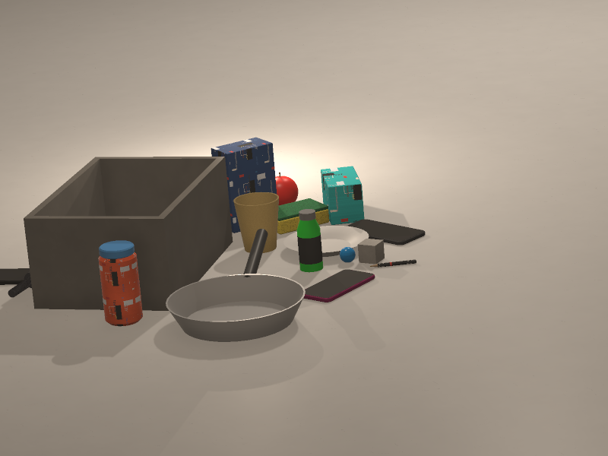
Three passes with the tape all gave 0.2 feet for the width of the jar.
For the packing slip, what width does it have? 0.2 feet, going by the figure you gave.
